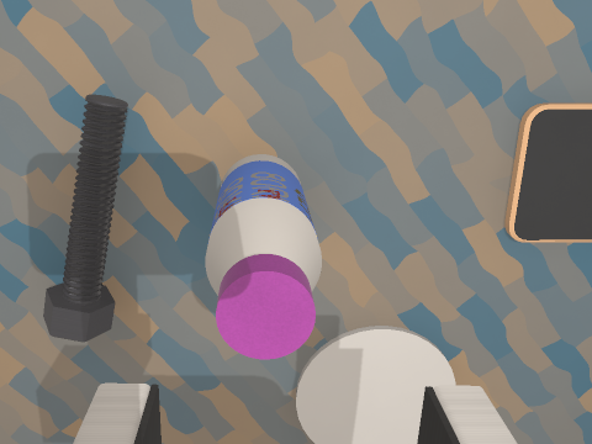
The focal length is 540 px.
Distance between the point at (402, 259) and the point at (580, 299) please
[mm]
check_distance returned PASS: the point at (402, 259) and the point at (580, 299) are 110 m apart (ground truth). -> 110 m can't be right. It looks like about 107 mm.
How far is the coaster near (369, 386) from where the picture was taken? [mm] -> 323 mm
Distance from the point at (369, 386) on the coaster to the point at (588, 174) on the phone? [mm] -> 166 mm
